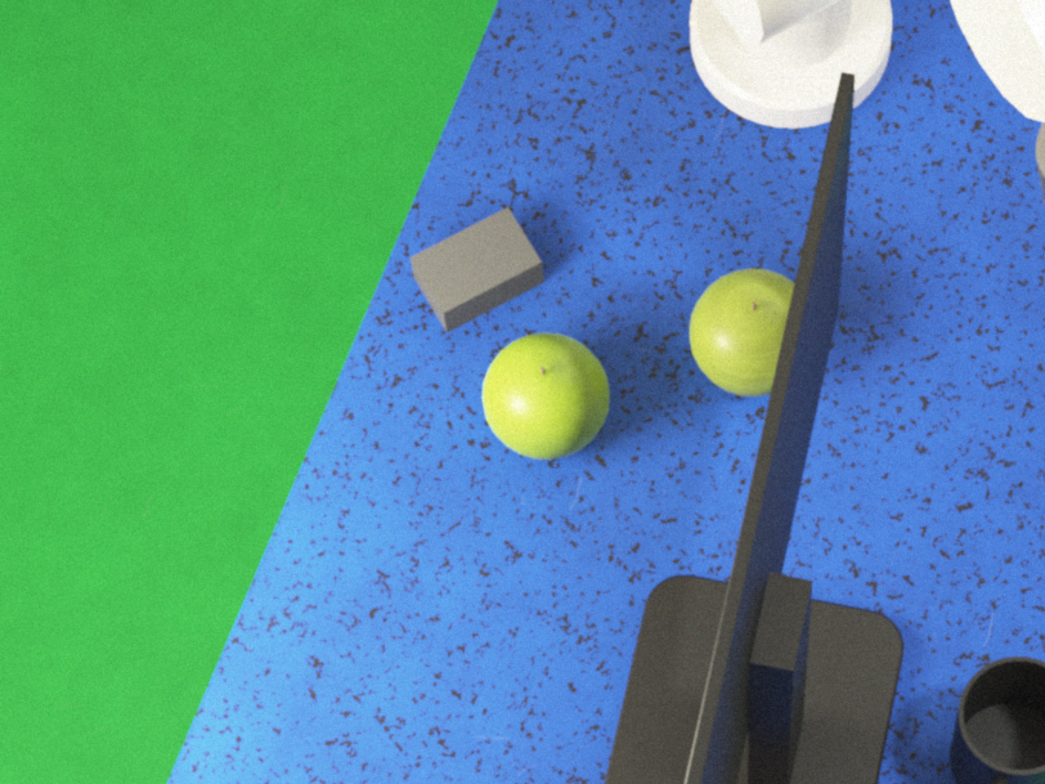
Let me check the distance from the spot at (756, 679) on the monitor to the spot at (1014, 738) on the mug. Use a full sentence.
The straight-line distance between the spot at (756, 679) on the monitor and the spot at (1014, 738) on the mug is 0.3 m.
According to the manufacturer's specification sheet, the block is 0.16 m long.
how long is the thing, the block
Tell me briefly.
Along its longest axis, the block measures 0.16 m.
